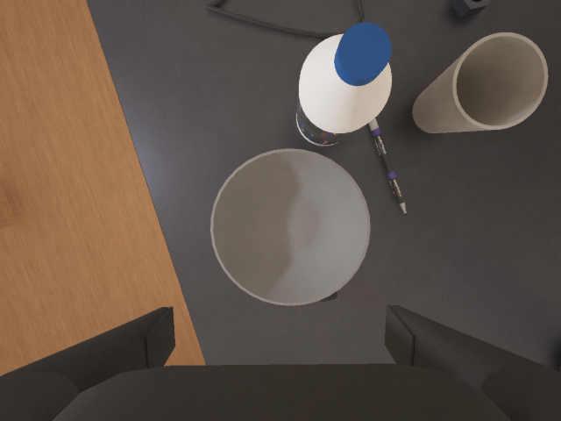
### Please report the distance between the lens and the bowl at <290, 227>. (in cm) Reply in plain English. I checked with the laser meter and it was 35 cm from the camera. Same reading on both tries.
35 cm from the camera.

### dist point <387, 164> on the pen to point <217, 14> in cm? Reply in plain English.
27 cm

